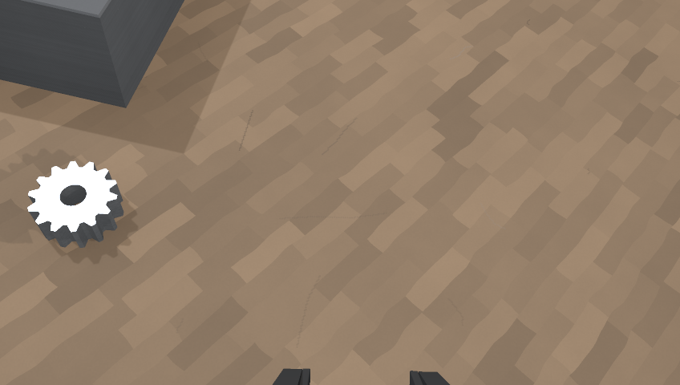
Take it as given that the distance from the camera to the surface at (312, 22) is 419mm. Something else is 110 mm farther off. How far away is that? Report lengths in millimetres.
529 mm
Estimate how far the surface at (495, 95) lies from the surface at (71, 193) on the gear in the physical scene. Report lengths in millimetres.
277 mm
